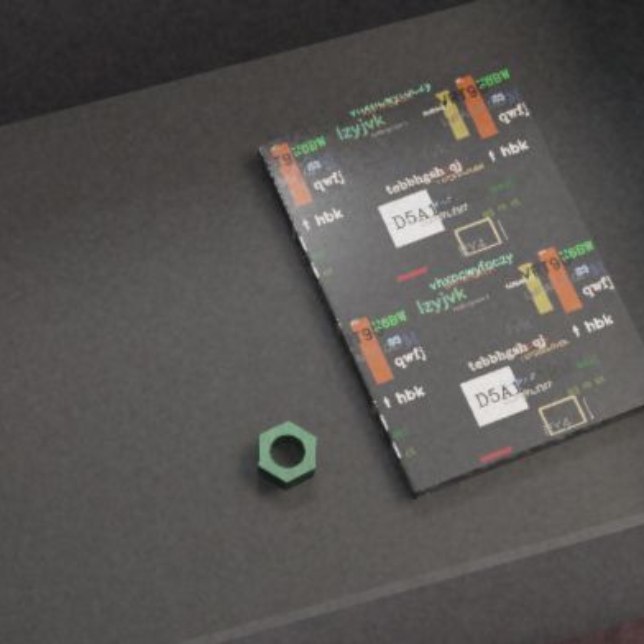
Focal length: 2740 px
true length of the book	23 centimeters
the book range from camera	160 centimeters
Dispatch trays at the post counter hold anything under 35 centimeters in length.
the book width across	16 centimeters
